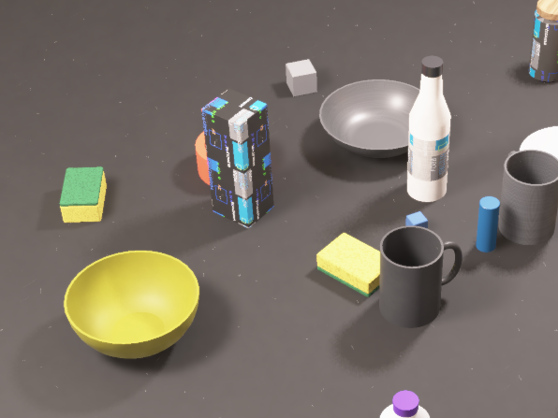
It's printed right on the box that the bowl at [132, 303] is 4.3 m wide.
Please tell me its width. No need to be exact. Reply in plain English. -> Roughly 0.2 m. The 4.3 m figure must have the wrong number or unit.
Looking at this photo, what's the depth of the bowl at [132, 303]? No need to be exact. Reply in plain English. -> Around 1.7 m.
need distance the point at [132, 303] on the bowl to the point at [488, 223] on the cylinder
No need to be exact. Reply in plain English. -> 0.5 m or so.
